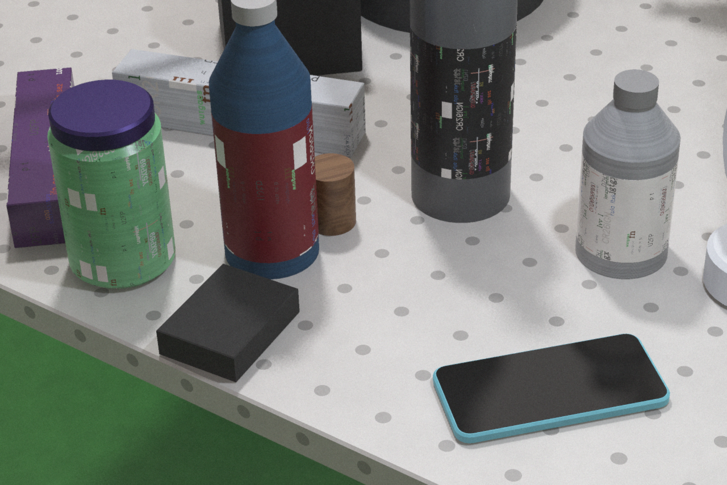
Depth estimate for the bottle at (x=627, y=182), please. About 110.4 cm
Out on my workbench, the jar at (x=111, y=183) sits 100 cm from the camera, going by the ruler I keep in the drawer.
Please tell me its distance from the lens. 100 cm
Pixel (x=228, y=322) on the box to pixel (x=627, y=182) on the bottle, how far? About 26.2 cm
